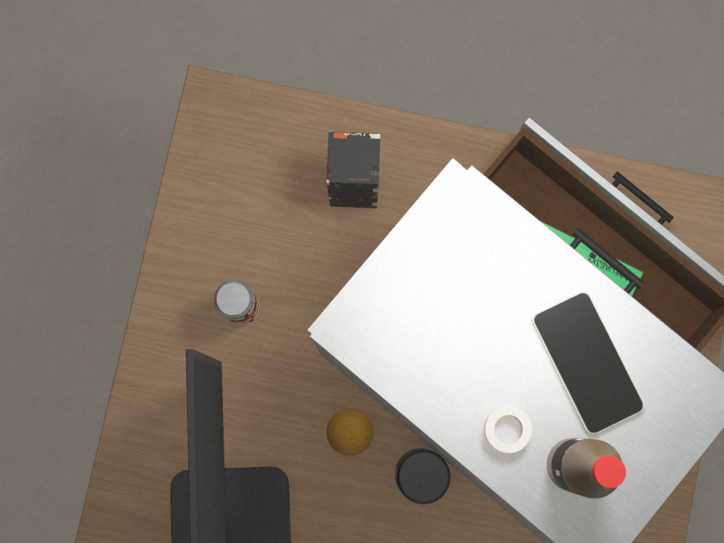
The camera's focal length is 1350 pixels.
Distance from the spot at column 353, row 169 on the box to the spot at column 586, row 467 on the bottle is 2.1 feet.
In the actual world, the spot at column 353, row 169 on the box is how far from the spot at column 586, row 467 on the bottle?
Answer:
Straight line: 2.1 feet.
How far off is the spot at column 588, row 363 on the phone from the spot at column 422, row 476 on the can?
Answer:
I get 1.4 feet.
